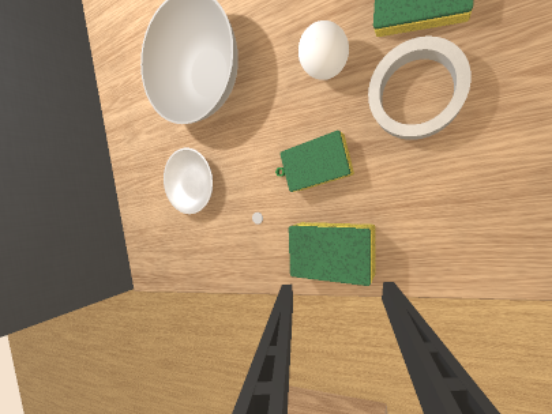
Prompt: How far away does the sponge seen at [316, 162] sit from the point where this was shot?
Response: 332 mm.

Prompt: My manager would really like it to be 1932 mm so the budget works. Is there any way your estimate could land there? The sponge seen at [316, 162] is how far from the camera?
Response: 332 mm.

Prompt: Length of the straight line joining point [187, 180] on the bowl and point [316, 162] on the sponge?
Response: 247 mm.

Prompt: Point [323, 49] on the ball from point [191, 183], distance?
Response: 296 mm.

